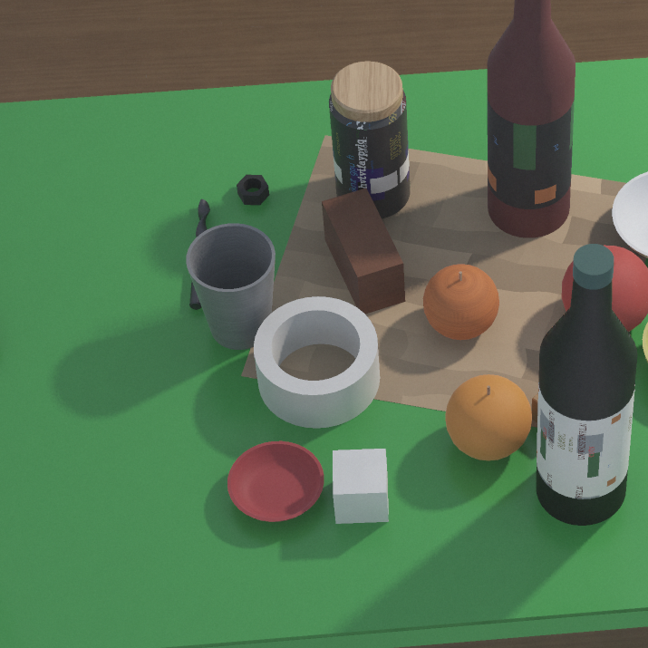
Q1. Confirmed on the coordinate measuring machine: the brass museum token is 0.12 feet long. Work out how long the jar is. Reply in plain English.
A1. Around 0.4 feet, longest side.

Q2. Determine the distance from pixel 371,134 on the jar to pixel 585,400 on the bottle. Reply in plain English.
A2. The distance is about 1.2 feet.

